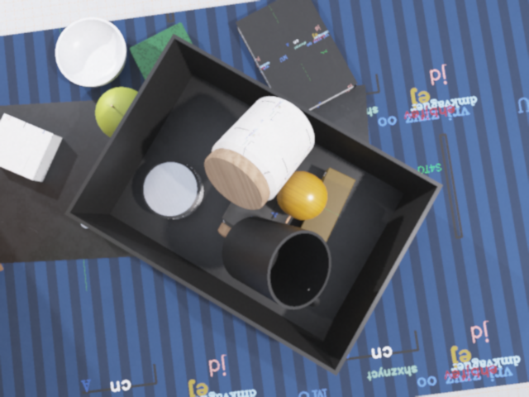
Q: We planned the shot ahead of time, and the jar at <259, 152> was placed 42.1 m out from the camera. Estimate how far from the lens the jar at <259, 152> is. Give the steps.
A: 42.1 m can't be right, so I'll go by the picture.
True span ~ 8.2 cm
Edge pixels: (233, 126), (288, 178)
Apparent span = sqrt((288 - 233)**2 + (178 - 126)**2) = 76 px
Focal length ~ 380 px
Distance from the camera = focal length * true span / apparent span = 380 * 8.2 / 76 = 41.0 cm
